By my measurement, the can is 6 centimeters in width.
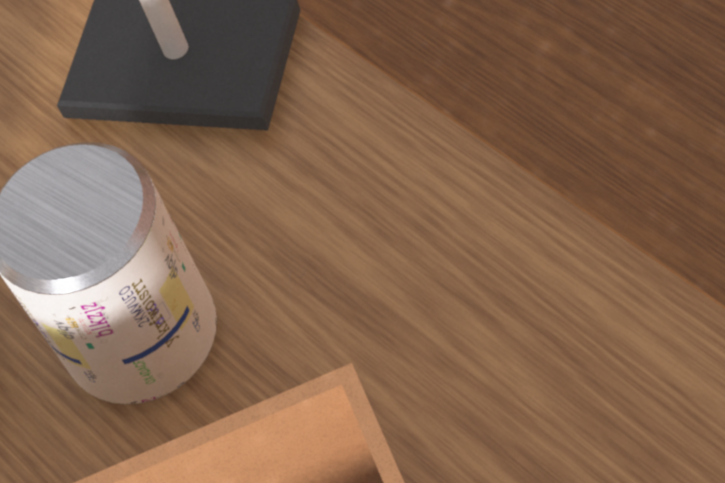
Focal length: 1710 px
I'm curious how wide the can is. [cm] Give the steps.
True span: about 6.0 cm (given)
Answer: 6.0 cm
